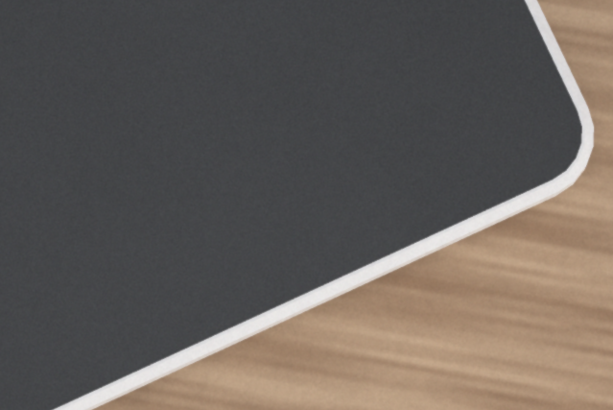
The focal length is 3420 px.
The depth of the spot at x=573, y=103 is 0.566 m.
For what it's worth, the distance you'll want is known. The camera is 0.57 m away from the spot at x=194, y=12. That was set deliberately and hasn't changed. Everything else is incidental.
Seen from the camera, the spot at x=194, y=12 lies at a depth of 0.57 m.
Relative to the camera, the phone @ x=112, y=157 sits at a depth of 0.567 m.
